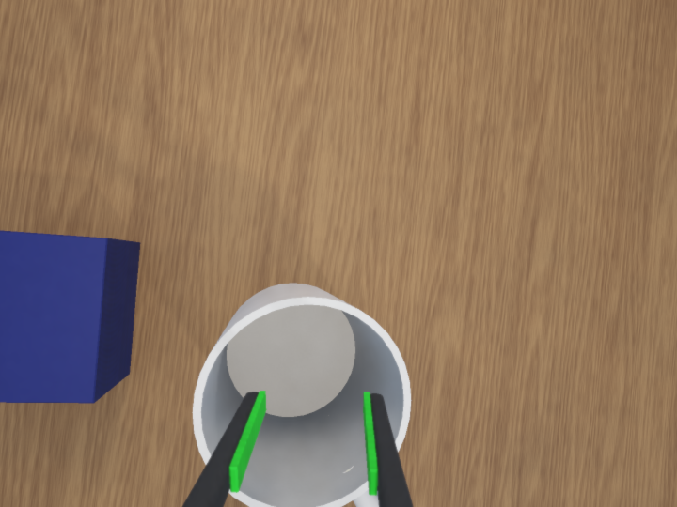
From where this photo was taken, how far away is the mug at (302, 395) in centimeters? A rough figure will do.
approx. 25 centimeters
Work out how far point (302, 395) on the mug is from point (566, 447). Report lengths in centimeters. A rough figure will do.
approx. 19 centimeters
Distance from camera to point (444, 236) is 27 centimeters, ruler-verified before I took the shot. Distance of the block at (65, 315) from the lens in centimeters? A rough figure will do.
approx. 18 centimeters
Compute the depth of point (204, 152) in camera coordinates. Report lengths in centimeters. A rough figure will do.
approx. 24 centimeters
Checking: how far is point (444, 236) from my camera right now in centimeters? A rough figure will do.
27 centimeters
